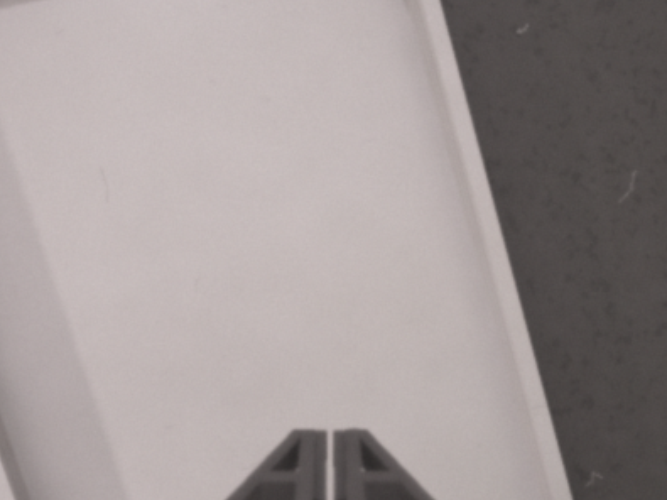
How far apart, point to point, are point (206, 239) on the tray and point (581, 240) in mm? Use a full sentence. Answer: Going straight from point (206, 239) on the tray to point (581, 240) covers 122 millimeters.
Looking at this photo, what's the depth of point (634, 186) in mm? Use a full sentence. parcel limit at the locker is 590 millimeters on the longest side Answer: The depth at point (634, 186) is 235 millimeters.
